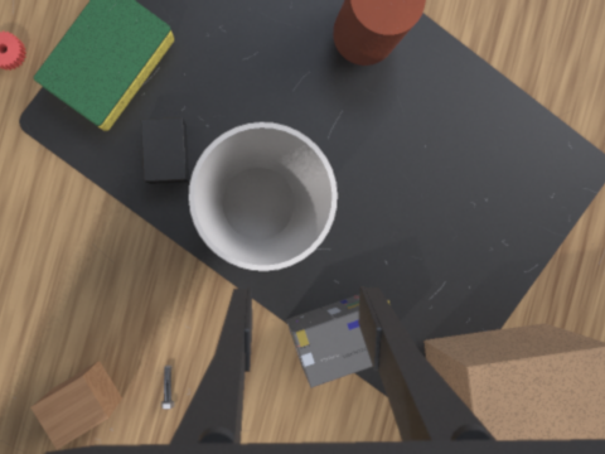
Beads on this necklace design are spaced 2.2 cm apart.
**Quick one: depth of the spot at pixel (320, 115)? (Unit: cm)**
42.7 cm.

